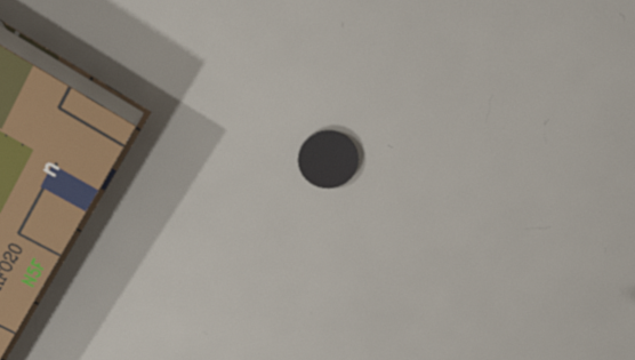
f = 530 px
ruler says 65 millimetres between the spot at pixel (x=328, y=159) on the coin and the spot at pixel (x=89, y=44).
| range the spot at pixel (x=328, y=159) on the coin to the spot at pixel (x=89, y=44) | 65 millimetres |
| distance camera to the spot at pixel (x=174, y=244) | 148 millimetres |
